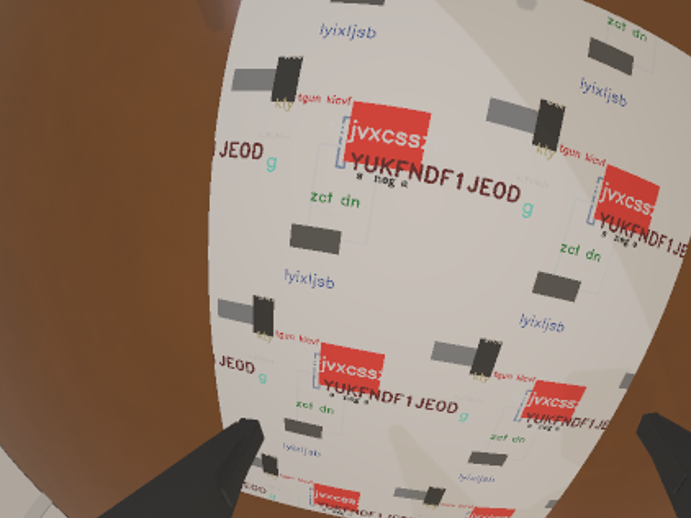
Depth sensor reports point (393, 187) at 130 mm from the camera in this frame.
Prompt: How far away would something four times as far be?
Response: 520 mm.

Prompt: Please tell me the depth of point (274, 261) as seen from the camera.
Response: 148 mm.

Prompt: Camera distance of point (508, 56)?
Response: 108 mm.

